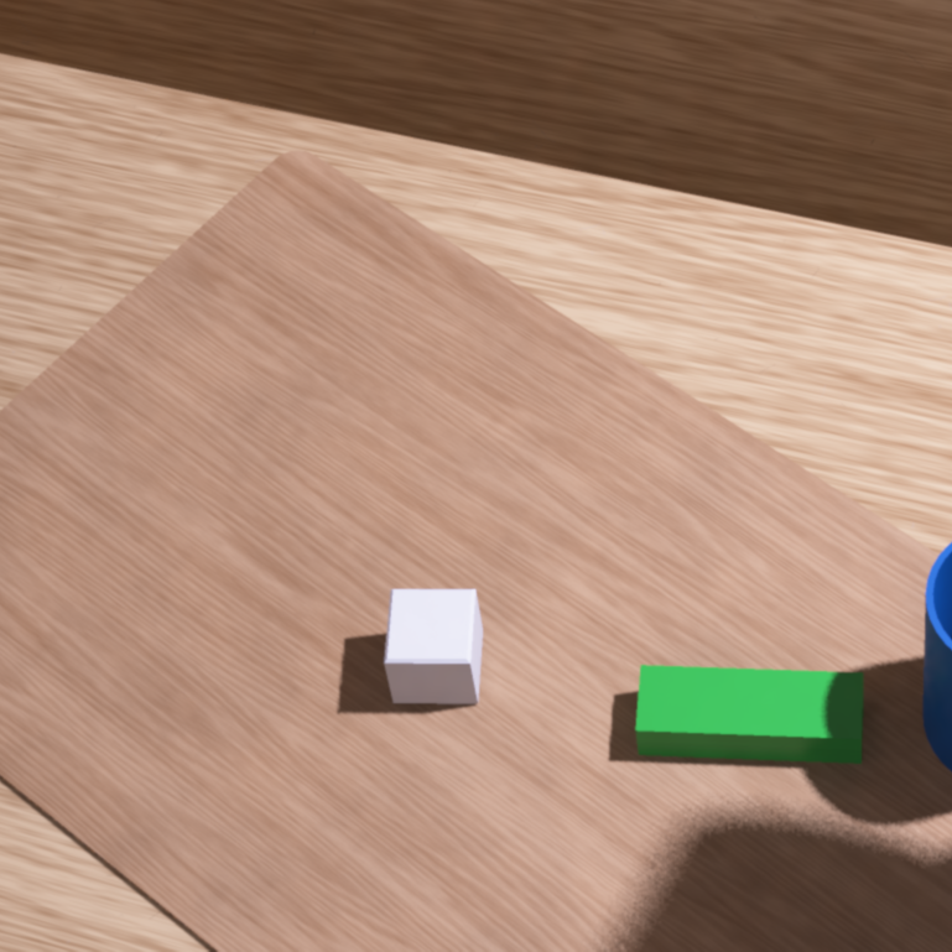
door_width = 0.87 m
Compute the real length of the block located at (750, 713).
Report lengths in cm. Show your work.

Depth ≈ 142.6 cm
Endpoints: (638, 709), (862, 718)
Apparent size = √((862 − 638)² + (718 − 709)²) = 224 px
Focal length ≈ 3330 px
True size = depth × apparent size ÷ focal length = 142.6 × 224 ÷ 3330 = 9.6 cm
